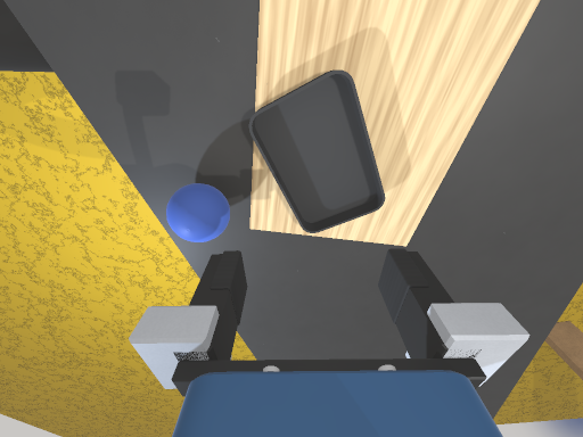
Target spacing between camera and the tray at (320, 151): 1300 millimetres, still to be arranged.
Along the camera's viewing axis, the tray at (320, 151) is 242 millimetres out.
